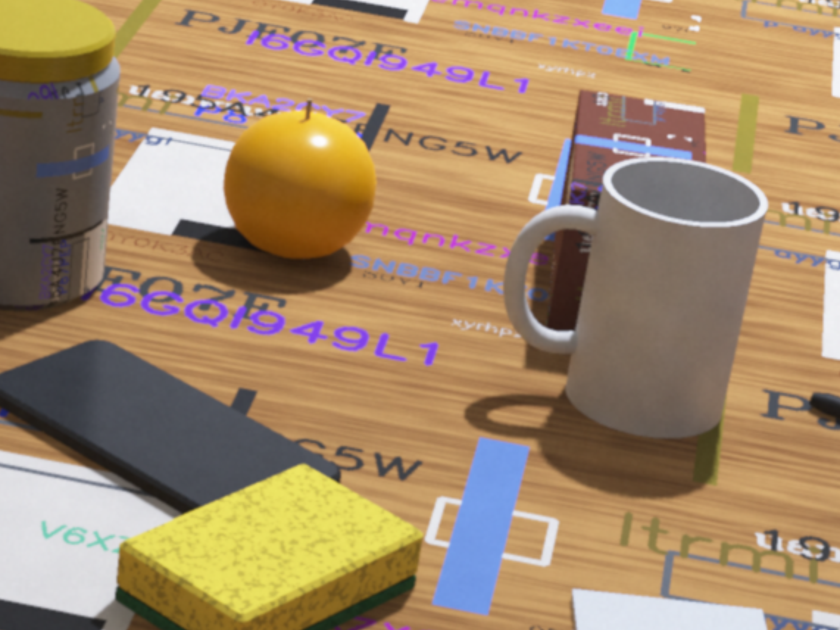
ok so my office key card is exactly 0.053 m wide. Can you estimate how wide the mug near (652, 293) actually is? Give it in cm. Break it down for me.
Distance from the camera ≈ 112.3 cm
Edges: (506, 263), (742, 315)
Apparent size = √((742 - 506)² + (315 - 263)²) = 242 px
Focal length ≈ 2570 px
Actual size = distance from the camera × apparent size / focal length = 112.3 × 242 / 2570 = 10.6 cm
